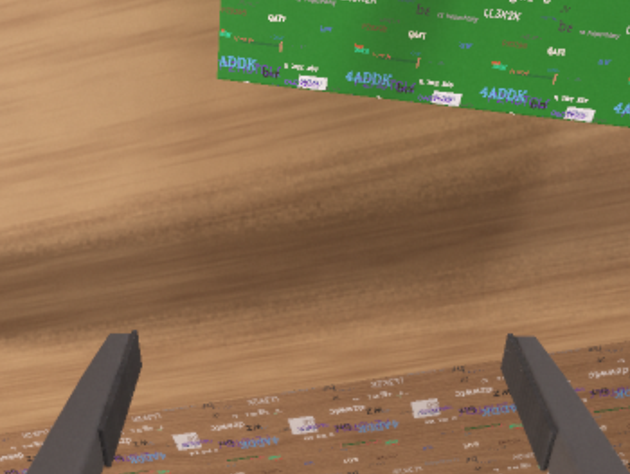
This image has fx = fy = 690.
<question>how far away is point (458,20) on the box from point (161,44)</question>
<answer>16.2cm.</answer>
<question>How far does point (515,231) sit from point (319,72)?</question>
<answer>18.4cm.</answer>
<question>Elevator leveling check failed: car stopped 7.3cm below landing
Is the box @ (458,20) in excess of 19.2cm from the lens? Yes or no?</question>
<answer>Yes.</answer>
